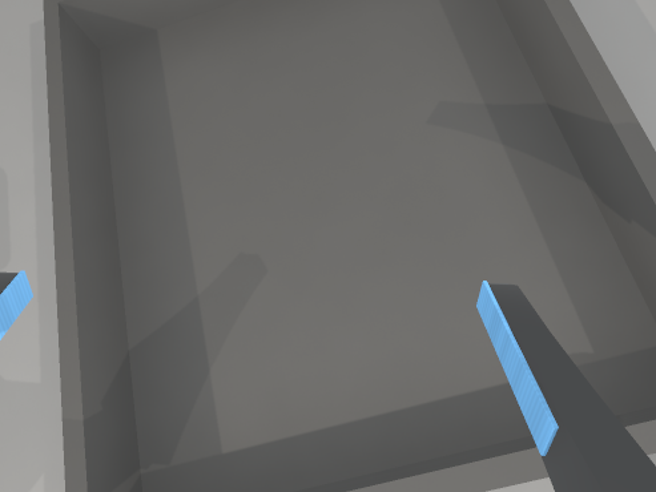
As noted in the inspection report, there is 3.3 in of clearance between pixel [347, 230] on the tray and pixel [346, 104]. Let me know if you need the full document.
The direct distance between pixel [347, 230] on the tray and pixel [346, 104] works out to 3.3 in.
